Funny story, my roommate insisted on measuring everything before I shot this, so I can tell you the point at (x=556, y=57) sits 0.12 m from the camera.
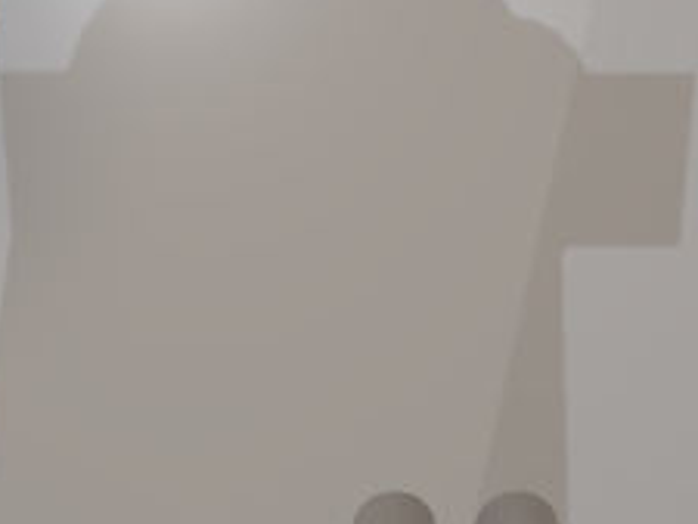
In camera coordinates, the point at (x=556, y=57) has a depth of 0.12 m.
